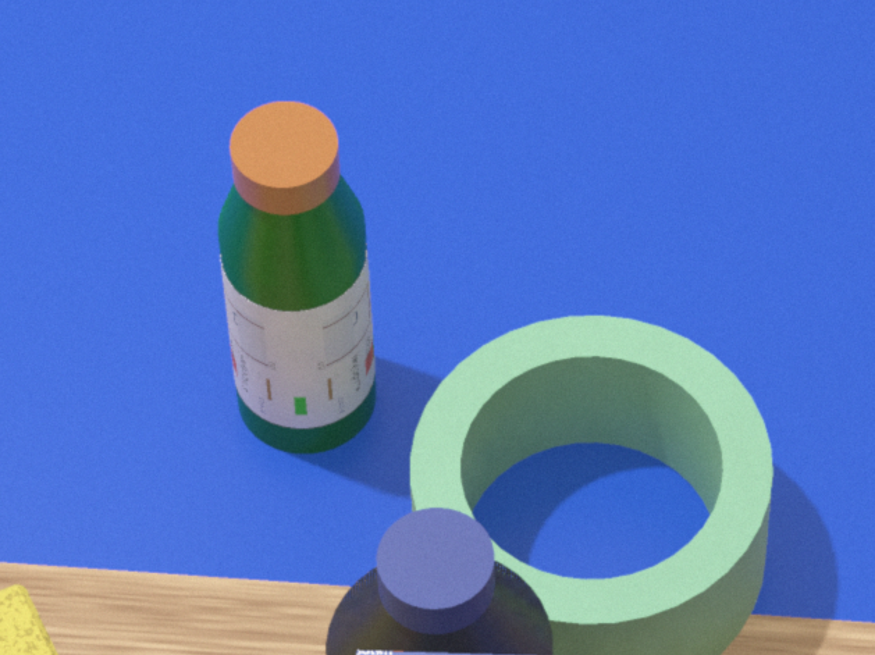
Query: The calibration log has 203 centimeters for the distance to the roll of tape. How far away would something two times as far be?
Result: 406 centimeters
